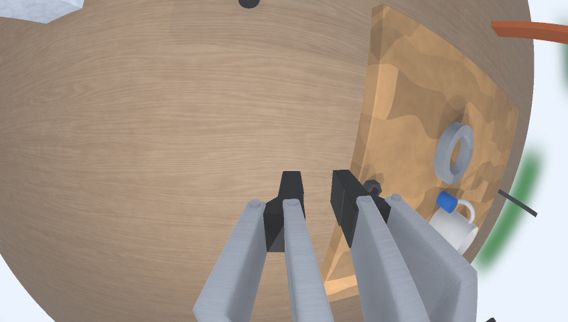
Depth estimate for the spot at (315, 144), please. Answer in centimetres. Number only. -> 95.6
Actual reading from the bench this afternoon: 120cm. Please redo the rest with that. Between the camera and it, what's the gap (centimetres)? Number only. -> 120
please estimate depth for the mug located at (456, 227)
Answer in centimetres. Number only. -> 35.9
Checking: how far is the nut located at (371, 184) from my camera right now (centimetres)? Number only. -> 31.4
